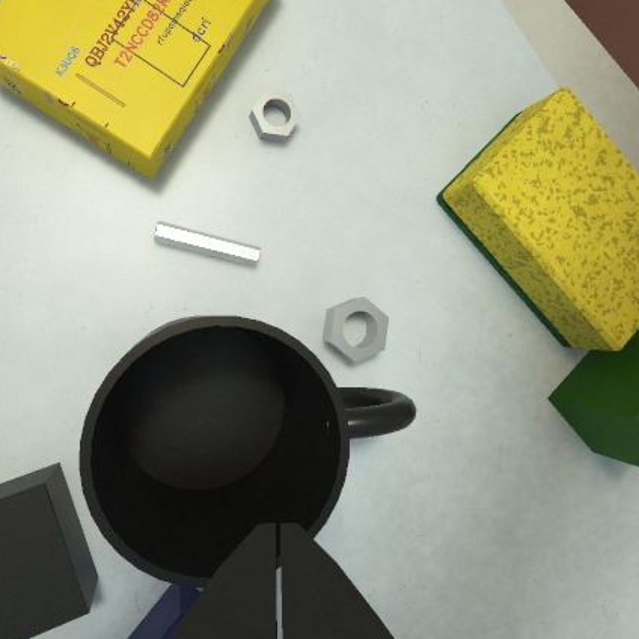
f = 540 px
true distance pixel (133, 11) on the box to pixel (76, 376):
0.146 m
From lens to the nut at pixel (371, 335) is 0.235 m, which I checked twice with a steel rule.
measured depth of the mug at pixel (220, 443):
0.22 m
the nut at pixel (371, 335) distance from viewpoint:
0.235 m
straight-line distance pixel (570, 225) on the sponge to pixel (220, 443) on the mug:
0.172 m
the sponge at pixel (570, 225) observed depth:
0.231 m
